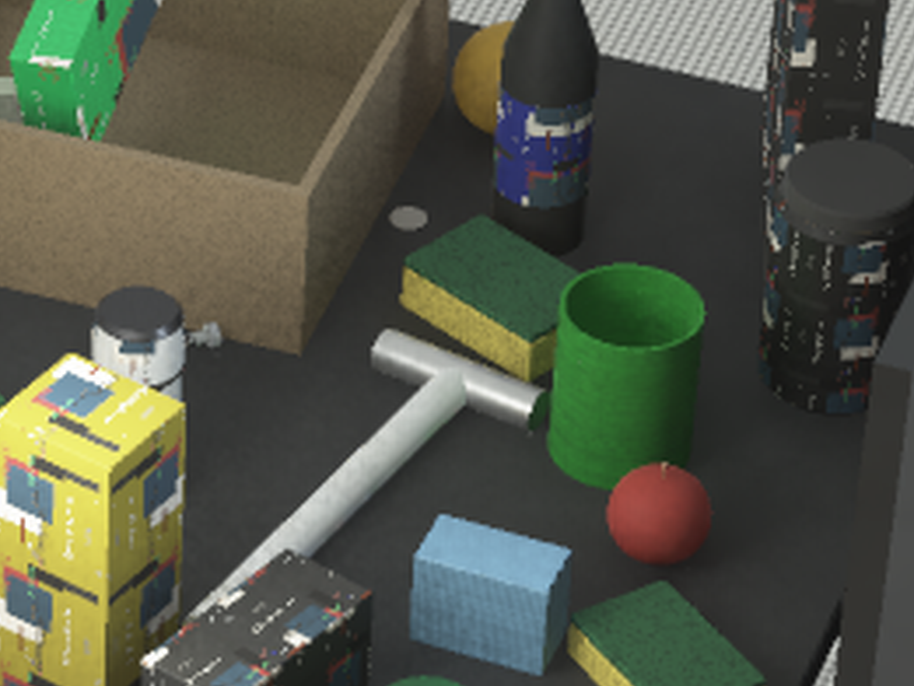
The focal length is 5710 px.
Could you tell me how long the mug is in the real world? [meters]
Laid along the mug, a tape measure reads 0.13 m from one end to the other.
0.13

